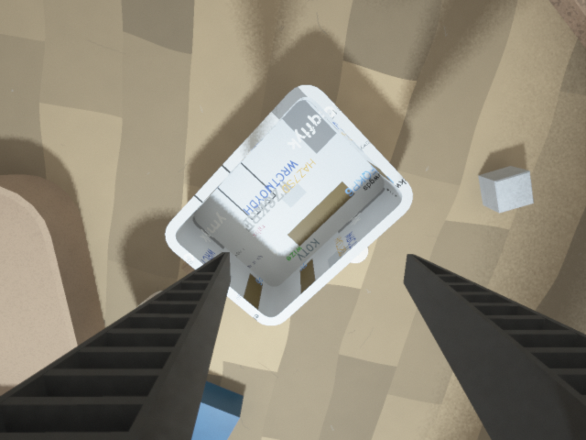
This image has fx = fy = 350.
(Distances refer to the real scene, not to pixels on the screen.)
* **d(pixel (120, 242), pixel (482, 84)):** 289 millimetres
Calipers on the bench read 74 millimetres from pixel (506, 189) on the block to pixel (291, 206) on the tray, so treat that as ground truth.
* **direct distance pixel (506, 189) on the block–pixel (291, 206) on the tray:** 74 millimetres
